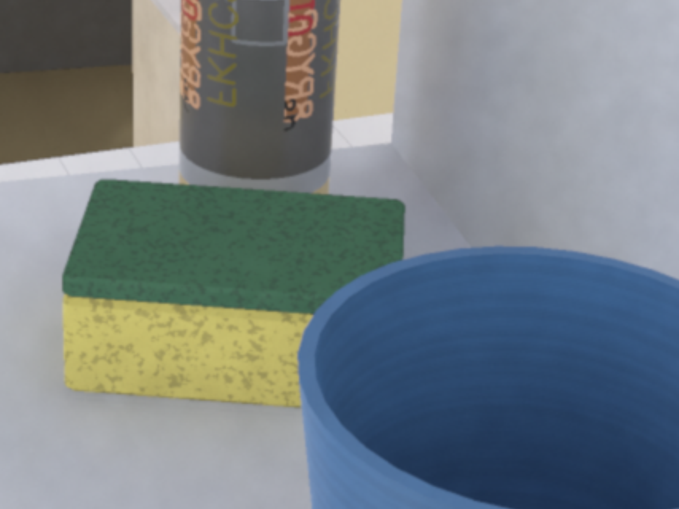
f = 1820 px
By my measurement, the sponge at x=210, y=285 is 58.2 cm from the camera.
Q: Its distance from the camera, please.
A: The distance from the camera to the sponge at x=210, y=285 is 58.2 cm.
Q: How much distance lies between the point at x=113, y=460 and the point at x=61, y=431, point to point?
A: A string stretched from the point at x=113, y=460 to the point at x=61, y=431 would measure 2.3 cm.
